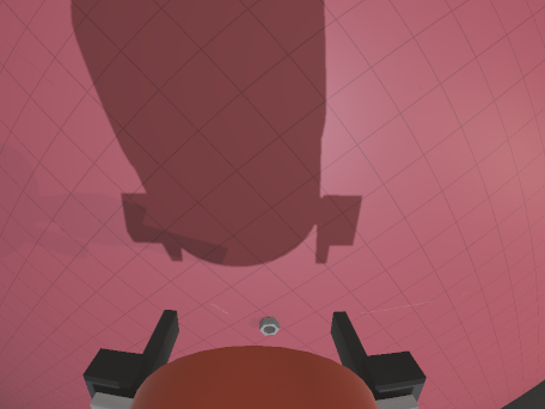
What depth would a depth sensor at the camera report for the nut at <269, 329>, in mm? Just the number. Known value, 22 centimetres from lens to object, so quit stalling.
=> 220
